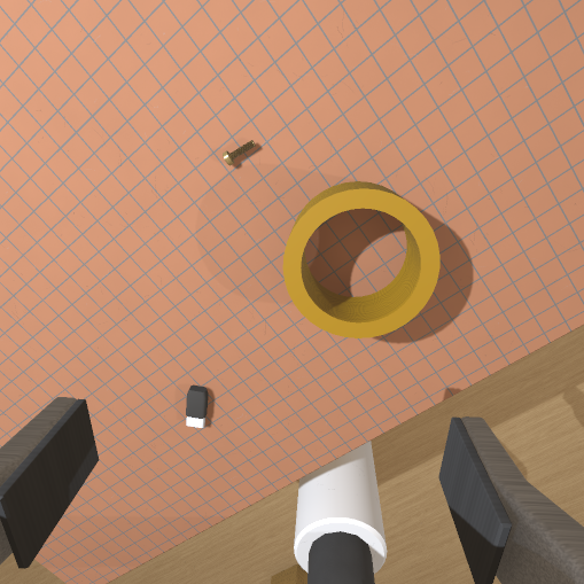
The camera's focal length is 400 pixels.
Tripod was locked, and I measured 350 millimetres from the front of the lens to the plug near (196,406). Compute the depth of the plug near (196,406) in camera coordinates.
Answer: 350 millimetres
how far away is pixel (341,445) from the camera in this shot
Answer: 365 millimetres
